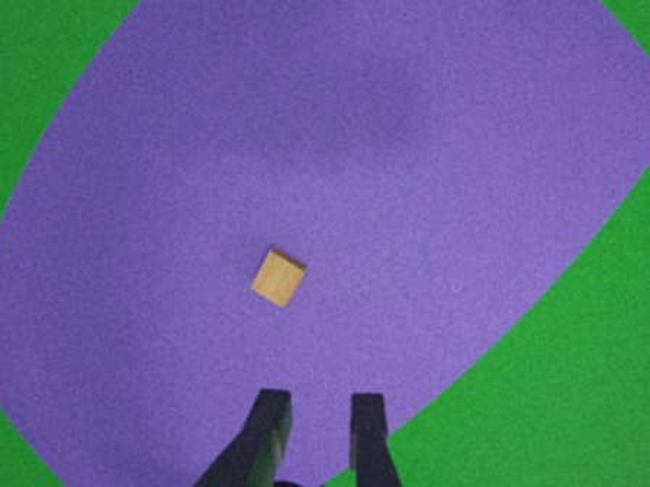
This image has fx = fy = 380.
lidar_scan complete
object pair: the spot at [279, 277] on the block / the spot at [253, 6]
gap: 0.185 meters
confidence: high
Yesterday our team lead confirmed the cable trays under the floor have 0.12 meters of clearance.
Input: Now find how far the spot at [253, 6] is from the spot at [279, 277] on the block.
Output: 0.185 meters
